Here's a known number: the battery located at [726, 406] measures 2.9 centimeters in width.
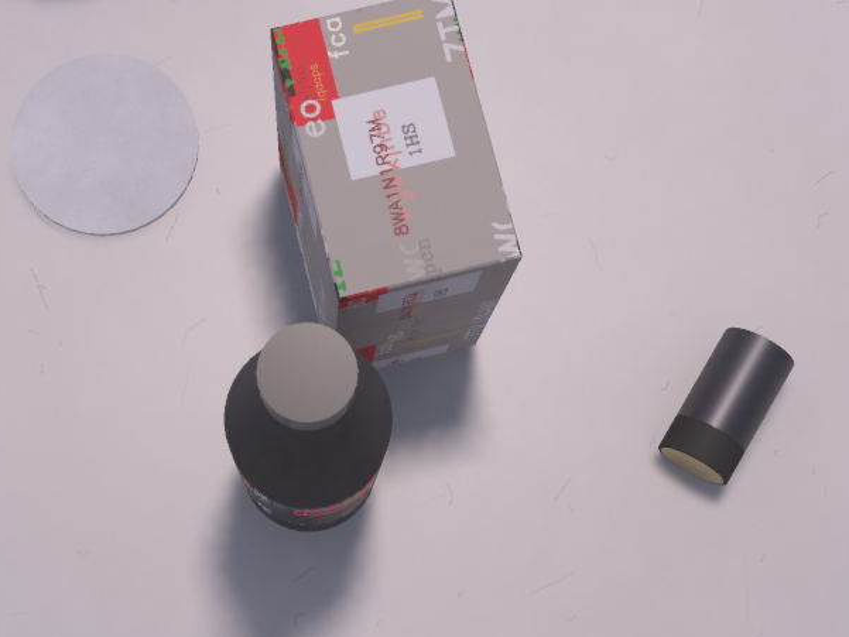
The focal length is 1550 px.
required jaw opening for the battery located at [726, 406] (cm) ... 2.9
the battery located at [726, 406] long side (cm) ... 6
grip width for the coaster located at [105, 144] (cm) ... 7.7
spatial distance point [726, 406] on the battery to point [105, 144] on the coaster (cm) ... 27.2
